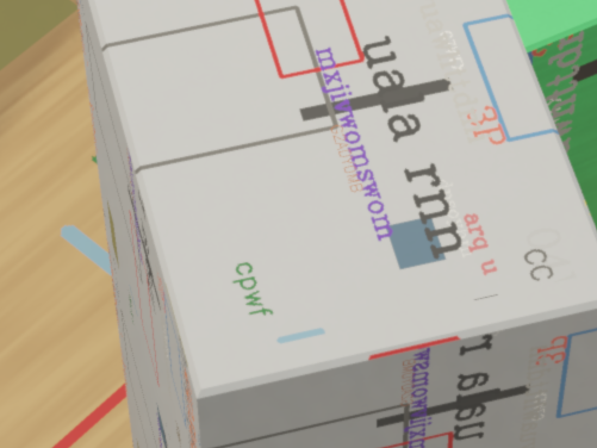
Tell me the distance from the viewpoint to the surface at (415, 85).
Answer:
361 millimeters
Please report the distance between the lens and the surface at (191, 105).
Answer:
359 millimeters
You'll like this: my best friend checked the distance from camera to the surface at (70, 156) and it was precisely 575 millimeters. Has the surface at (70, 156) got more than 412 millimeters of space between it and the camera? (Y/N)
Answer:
Y
